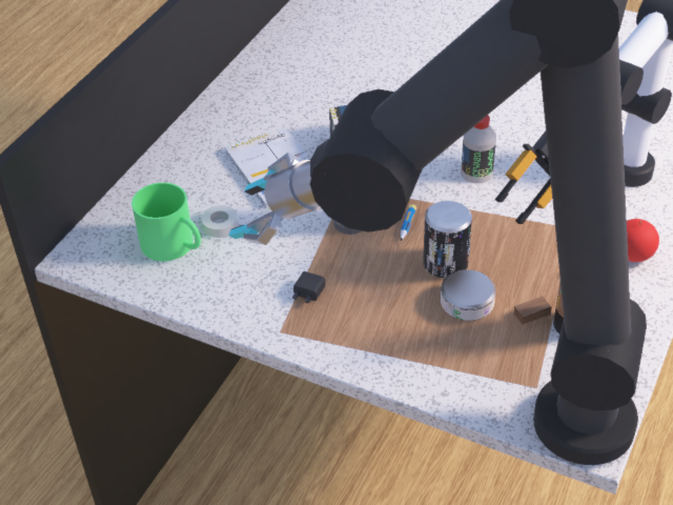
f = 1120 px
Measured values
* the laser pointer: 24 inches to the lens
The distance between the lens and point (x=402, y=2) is 95 inches.
